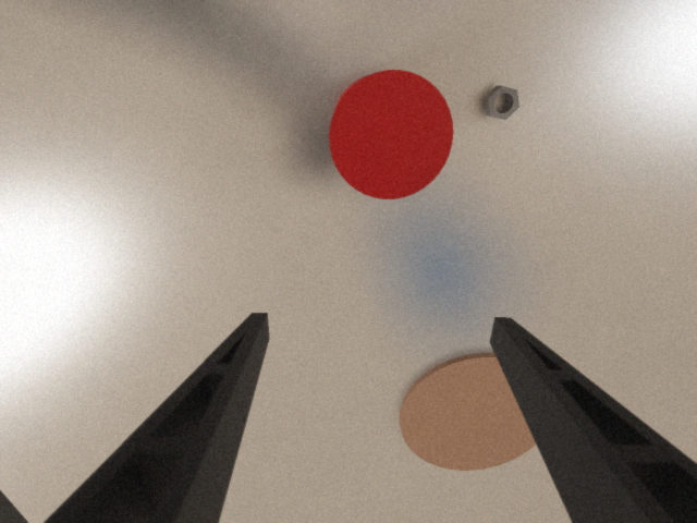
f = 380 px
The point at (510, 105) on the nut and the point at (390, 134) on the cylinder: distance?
About 8.5 cm
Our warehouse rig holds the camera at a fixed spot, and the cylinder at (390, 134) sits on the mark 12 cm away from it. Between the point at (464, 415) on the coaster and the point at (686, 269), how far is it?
About 15.3 cm
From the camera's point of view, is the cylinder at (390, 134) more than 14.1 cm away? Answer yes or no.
No
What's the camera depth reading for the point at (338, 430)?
About 26.2 cm
